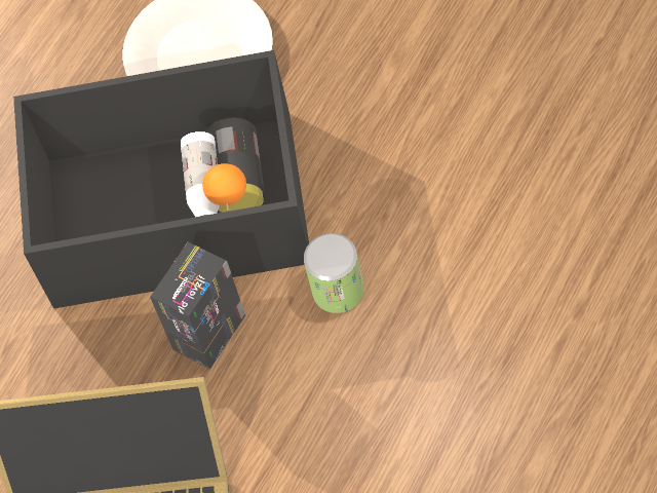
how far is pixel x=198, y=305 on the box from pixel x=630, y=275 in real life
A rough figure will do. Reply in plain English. I get 0.6 metres.
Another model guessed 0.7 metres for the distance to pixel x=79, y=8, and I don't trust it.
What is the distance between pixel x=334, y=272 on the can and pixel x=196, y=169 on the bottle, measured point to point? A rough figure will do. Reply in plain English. The distance is about 0.3 metres.
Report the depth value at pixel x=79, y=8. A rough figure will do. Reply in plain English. That's 3 metres.
